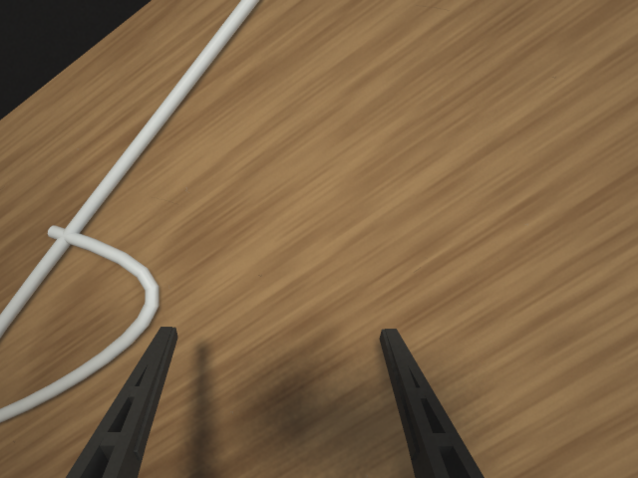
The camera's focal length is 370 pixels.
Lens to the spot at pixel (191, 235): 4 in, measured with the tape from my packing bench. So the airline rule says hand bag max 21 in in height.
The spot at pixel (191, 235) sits 4 in from the camera.
